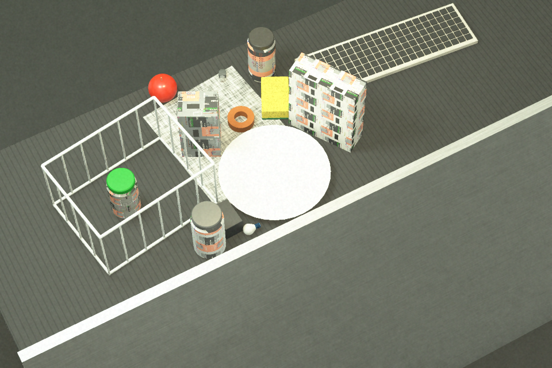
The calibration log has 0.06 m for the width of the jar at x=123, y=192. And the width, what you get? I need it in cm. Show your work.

Physical size = 6.0 cm (as stated)
There's nothing to calculate: the width is 6.0 cm.
